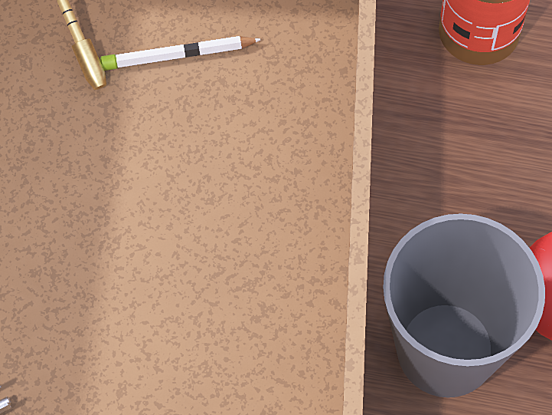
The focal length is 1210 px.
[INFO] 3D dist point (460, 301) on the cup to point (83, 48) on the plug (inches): 10.5
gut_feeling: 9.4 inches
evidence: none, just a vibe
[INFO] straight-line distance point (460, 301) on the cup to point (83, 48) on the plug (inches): 10.5
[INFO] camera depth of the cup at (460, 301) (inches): 25.9
